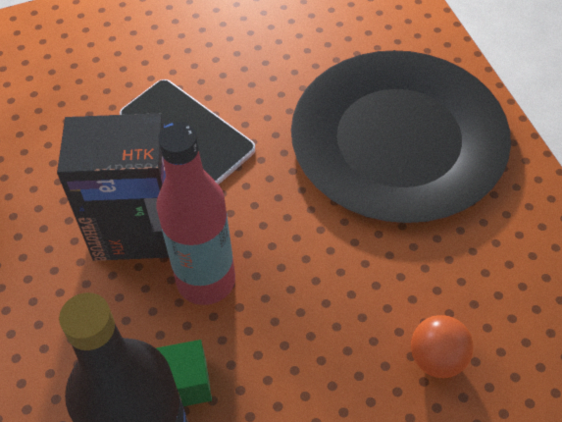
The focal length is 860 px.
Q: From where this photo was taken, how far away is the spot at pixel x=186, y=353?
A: 30.6 inches
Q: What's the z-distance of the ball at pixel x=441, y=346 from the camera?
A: 30 inches
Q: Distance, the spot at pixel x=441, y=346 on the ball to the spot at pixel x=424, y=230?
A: 6.5 inches
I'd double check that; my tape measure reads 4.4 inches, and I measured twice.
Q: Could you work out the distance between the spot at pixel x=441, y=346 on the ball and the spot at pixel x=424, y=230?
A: 4.4 inches
